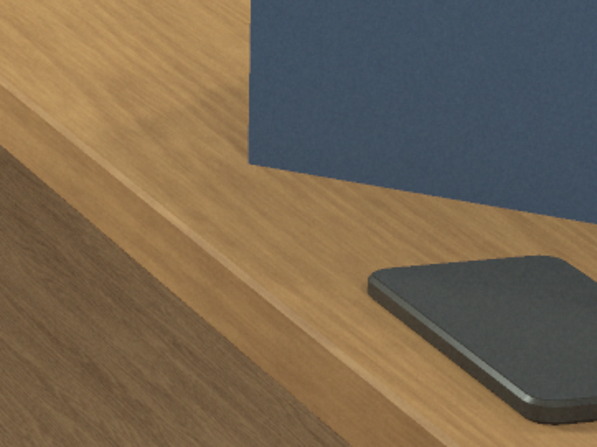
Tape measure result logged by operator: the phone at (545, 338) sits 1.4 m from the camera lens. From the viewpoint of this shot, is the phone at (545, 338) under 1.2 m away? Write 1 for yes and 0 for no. 0
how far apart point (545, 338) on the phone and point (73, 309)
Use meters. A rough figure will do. 2.8
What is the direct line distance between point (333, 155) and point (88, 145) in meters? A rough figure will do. 0.1
